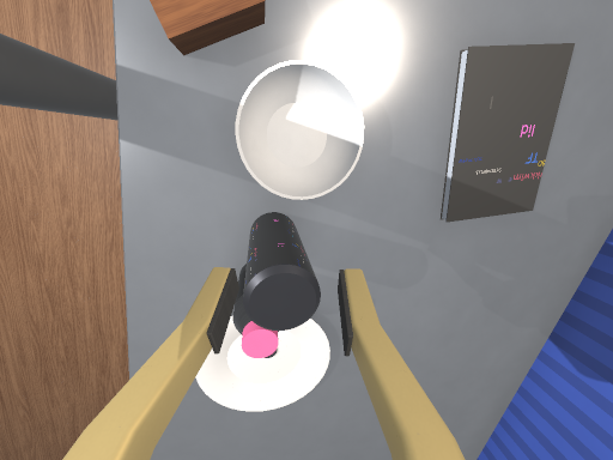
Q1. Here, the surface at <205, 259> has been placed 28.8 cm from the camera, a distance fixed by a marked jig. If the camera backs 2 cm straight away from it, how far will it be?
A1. 30.8 cm.

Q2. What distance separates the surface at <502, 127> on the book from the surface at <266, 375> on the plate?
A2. 43.2 cm.

